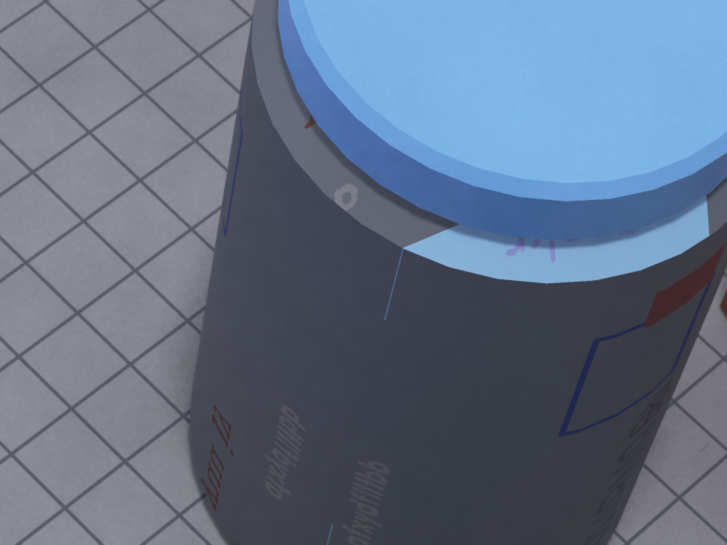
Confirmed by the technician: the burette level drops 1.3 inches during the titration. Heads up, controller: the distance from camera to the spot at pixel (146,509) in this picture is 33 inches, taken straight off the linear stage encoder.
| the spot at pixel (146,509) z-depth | 33 inches. |
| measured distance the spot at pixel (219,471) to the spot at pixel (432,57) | 7 inches. |
